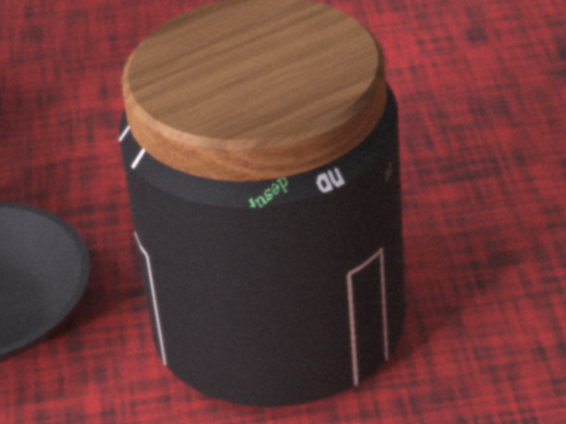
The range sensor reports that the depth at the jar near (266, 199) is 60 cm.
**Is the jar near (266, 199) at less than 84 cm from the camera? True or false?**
True

